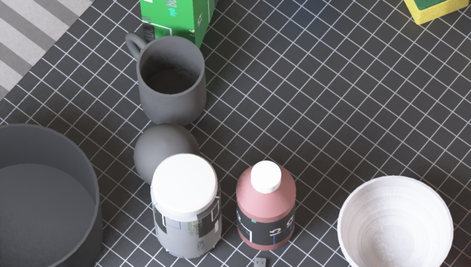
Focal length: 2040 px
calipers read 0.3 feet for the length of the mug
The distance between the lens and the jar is 6 feet.
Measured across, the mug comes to 0.2 feet.
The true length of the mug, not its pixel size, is 0.3 feet.
